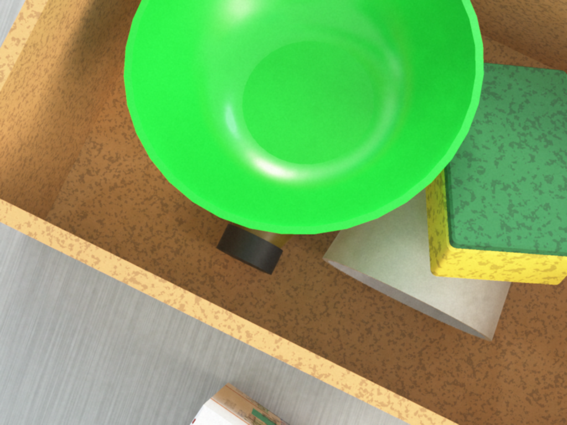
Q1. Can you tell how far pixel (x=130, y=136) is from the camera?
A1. 0.606 meters

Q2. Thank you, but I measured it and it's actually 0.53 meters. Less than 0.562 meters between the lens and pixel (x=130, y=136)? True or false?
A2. True

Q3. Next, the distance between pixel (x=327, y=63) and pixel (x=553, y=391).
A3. 0.183 meters

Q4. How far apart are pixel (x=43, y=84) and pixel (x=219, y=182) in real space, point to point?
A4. 0.072 meters

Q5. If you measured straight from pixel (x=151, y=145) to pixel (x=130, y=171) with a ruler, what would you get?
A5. 0.127 meters

